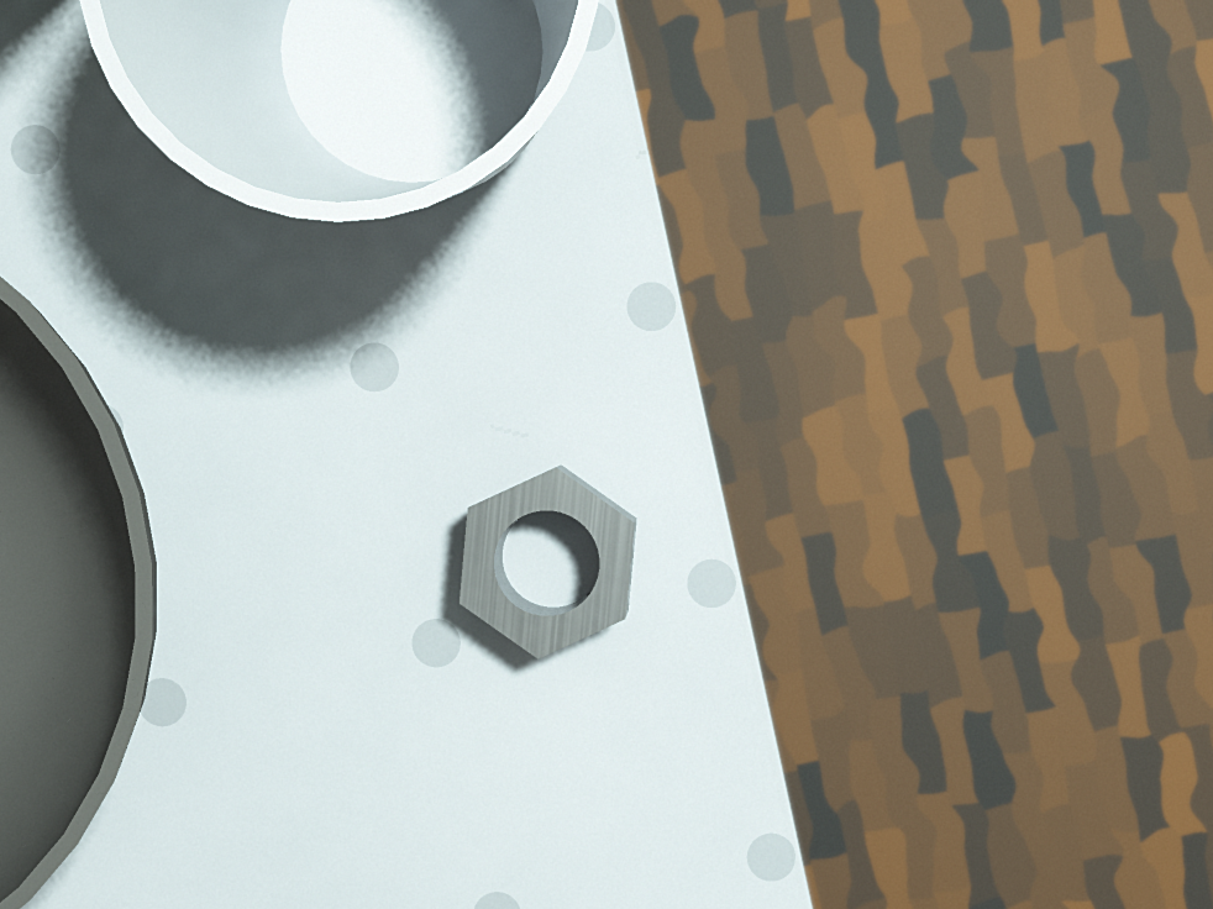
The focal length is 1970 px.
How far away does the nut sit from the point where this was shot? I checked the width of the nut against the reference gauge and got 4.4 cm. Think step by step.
True size: about 4.4 cm (given)
Edges: (459, 602), (636, 522)
Size in the image = sqrt((636 - 459)^2 + (602 - 522)^2) = 194 px
Depth = focal length * true size / size in the image = 1970 * 4.4 / 194 = 44.7 cm
